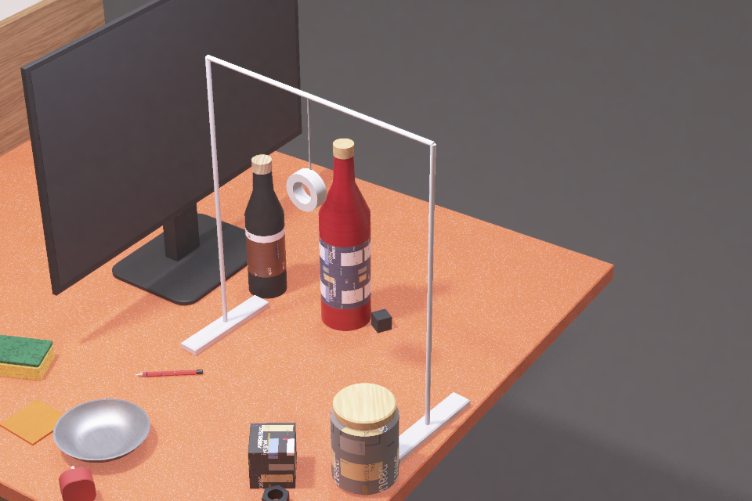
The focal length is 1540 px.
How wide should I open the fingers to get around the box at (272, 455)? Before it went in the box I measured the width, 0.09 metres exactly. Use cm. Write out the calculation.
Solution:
True span = 9.0 cm, as given
There's nothing to calculate: the width is 9.0 cm.
